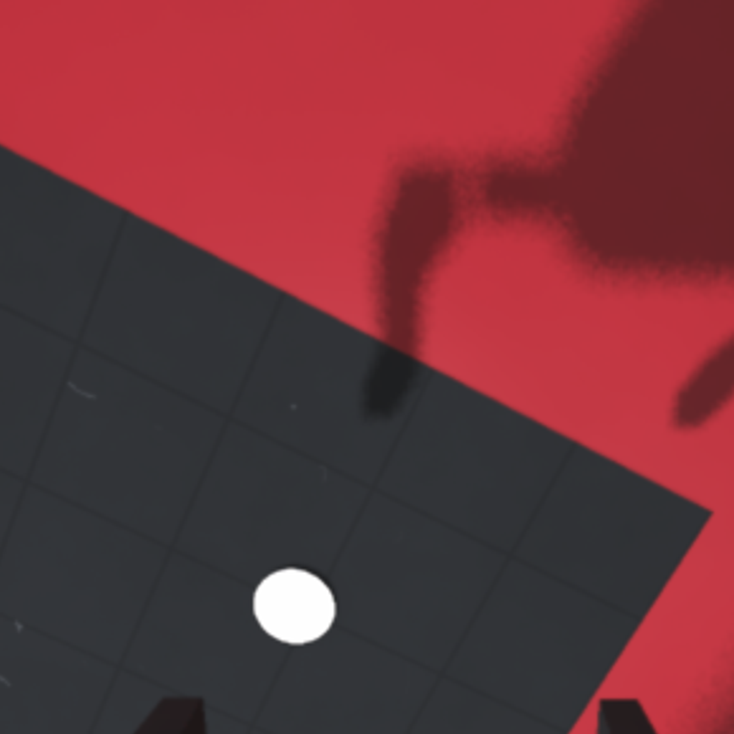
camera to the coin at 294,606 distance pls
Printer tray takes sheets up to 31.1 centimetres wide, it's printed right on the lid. Approximately 21.5 centimetres.
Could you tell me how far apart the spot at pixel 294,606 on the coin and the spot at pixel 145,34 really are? Approximately 16.2 centimetres.
